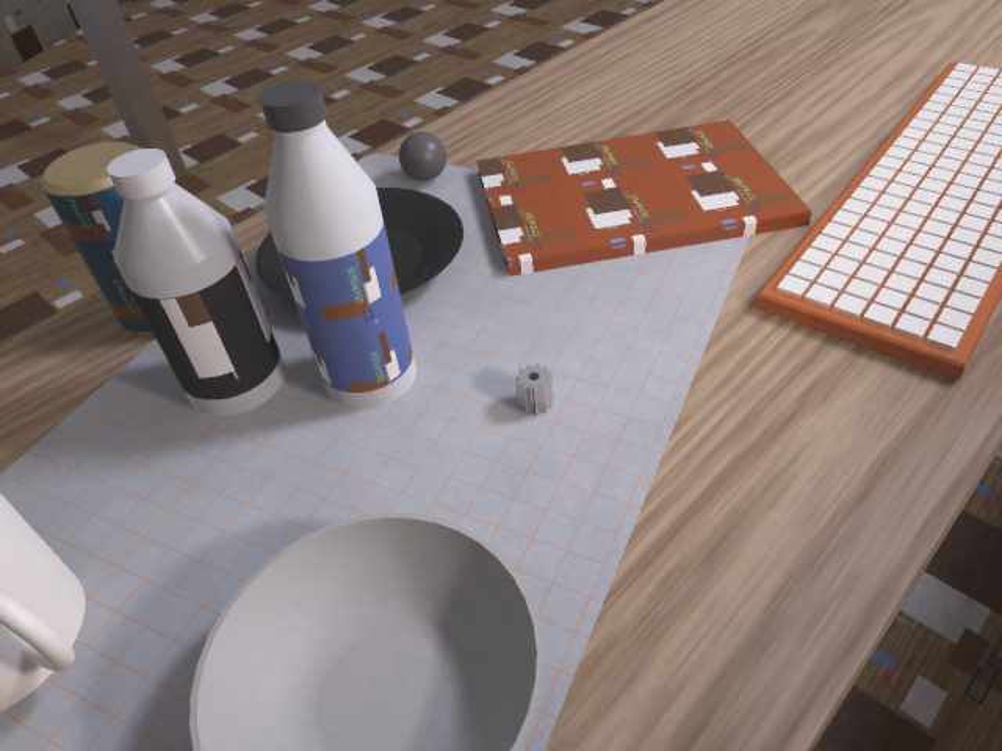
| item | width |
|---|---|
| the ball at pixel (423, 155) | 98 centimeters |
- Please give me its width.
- Roughly 3.9 centimeters. The 98 centimeters figure must have the wrong number or unit.
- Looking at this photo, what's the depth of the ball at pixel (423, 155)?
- Looks like 64.2 centimeters.
